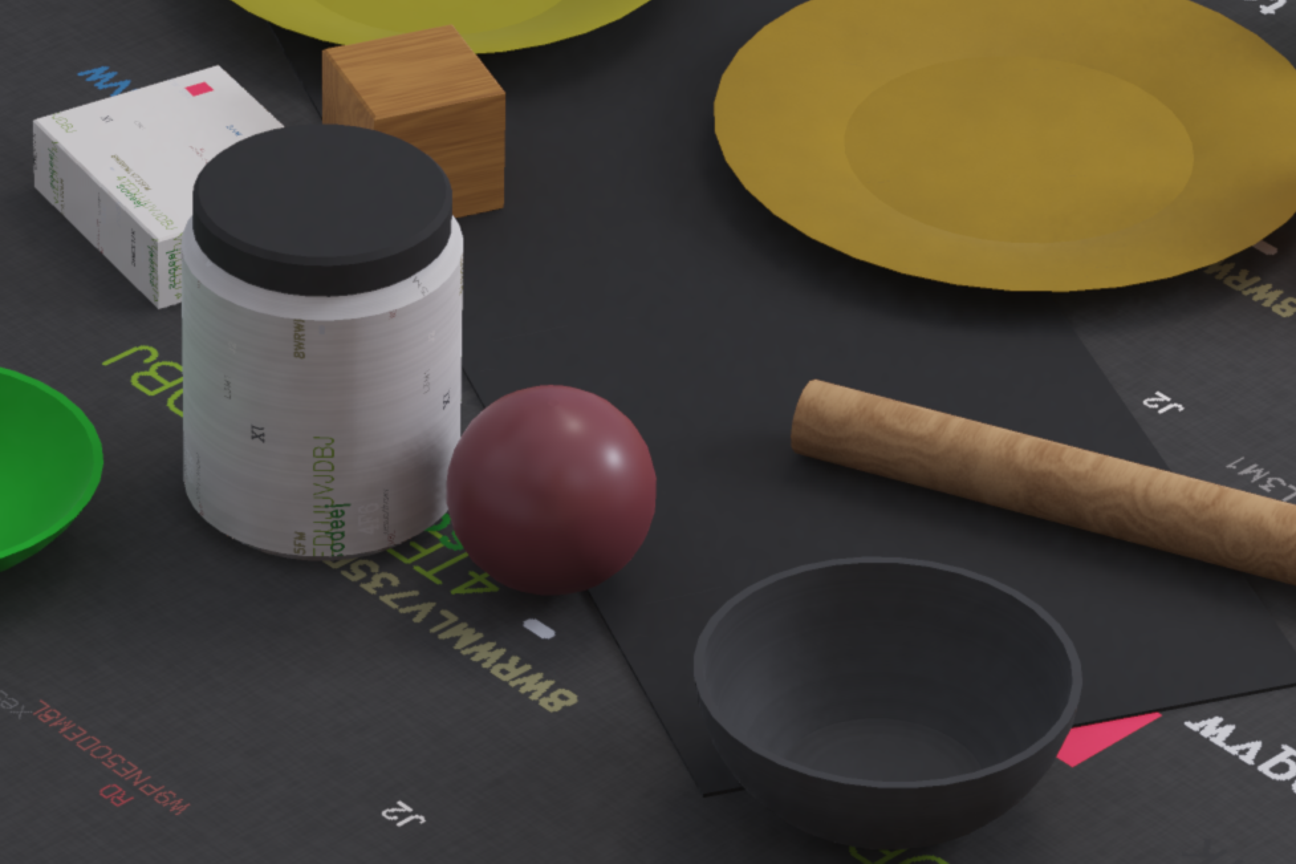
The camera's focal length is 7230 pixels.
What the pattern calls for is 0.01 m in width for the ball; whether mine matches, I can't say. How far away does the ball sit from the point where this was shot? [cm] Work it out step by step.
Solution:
True size ≈ 6.6 cm
Edge pixels: (449, 515), (651, 465)
Size in the image = √((651 - 449)² + (515 - 465)²) = 208 px
Depth = focal length × true size / size in the image = 7230 × 6.6 / 208 = 229.4 cm
